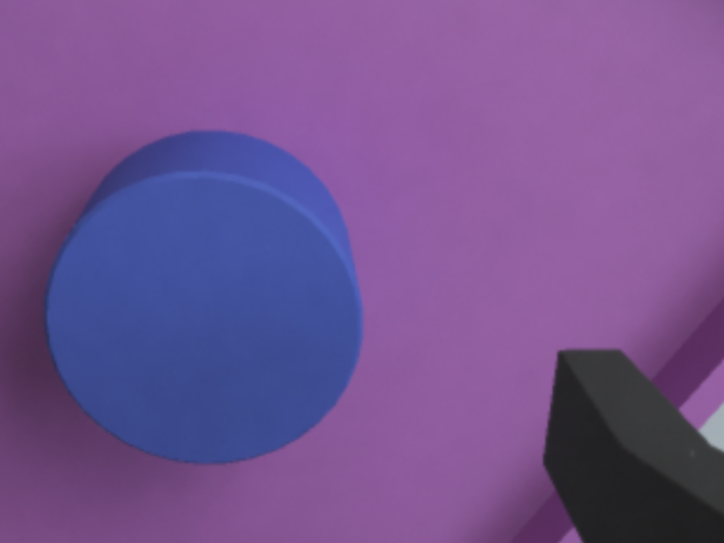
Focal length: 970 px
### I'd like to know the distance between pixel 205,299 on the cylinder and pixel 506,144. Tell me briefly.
Around 6.9 cm.

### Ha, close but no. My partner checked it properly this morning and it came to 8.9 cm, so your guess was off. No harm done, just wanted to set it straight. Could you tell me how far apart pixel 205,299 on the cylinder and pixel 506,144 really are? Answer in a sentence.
It comes to 8.9 cm.

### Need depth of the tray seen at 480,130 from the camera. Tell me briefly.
Depth: 25.4 cm.

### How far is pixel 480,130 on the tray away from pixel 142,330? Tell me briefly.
9.9 cm

